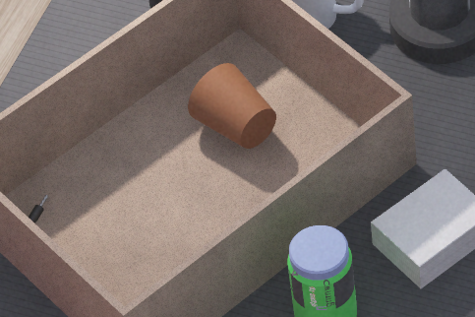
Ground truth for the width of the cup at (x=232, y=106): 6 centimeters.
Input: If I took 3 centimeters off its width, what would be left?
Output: 3 centimeters.
